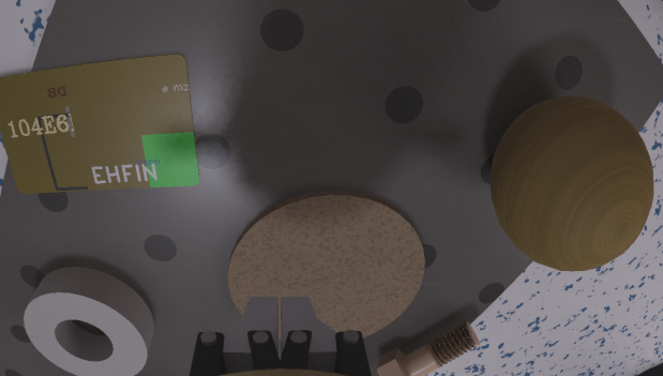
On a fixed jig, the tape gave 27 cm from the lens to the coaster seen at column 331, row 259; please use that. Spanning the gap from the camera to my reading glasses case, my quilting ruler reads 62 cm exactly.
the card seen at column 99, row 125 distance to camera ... 21 cm
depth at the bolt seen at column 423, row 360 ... 31 cm
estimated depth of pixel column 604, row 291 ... 34 cm
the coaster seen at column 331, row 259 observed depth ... 27 cm
